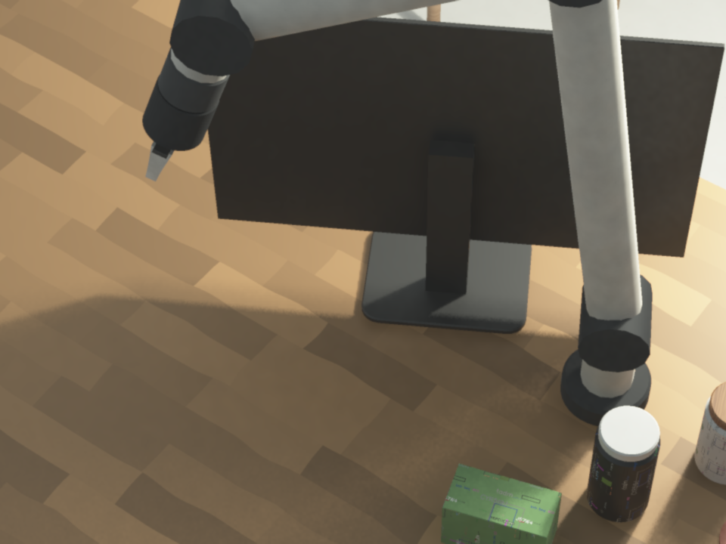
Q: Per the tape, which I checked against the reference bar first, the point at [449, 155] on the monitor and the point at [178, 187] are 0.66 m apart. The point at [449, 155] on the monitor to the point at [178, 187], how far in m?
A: 0.66
